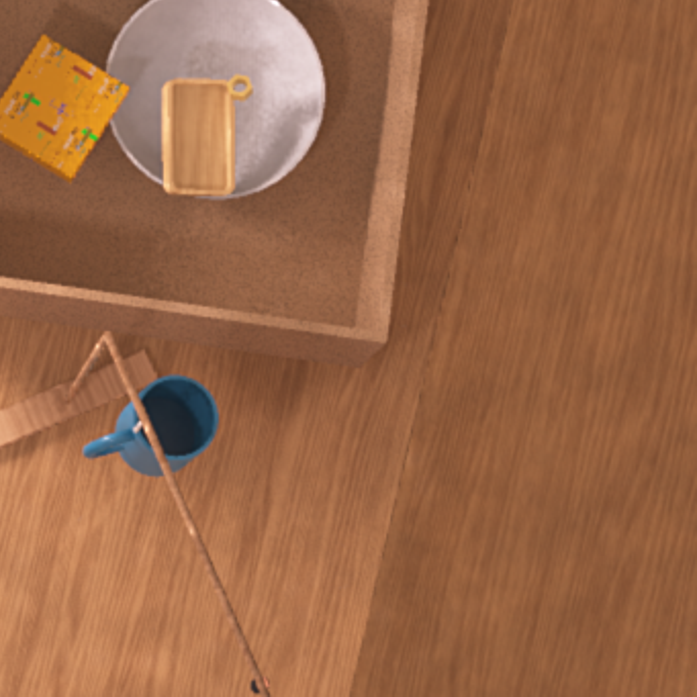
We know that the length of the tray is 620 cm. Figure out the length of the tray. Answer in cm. It looks closer to 10 cm, so I'd double-check that 620 cm.
